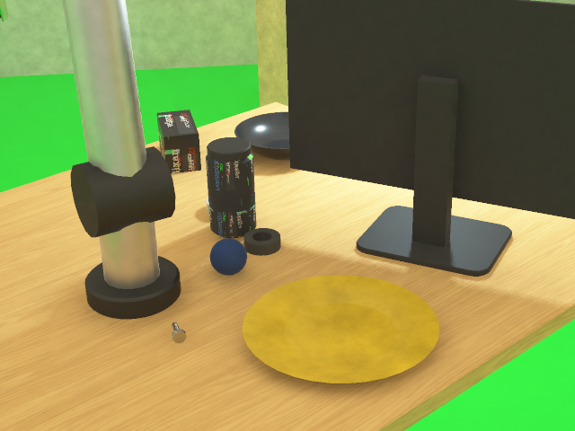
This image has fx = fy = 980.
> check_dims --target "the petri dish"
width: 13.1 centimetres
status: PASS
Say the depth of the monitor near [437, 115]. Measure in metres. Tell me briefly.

About 1.46 metres.

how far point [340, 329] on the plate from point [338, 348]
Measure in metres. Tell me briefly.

About 0.05 metres, straight-line.

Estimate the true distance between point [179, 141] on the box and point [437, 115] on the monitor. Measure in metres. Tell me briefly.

Roughly 0.57 metres in a straight line.

